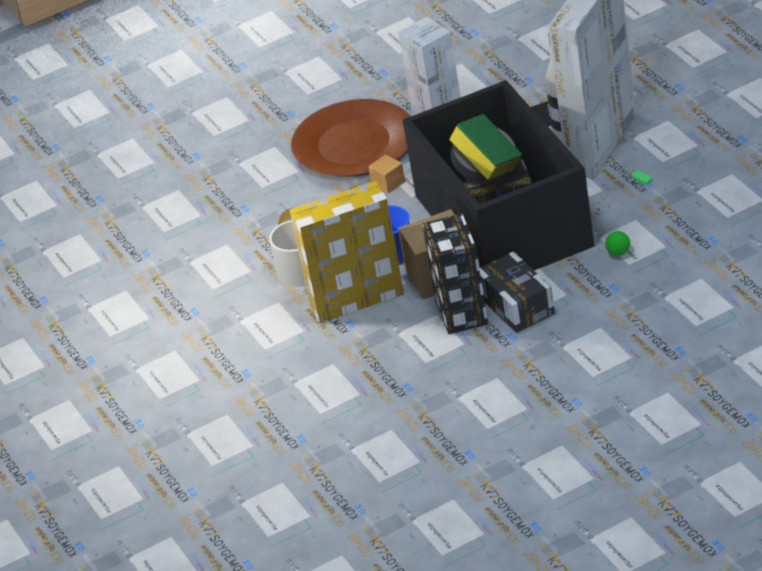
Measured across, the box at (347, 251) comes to 16 cm.
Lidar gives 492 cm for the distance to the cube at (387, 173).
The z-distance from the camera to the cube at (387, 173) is 492 cm.
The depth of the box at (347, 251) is 463 cm.
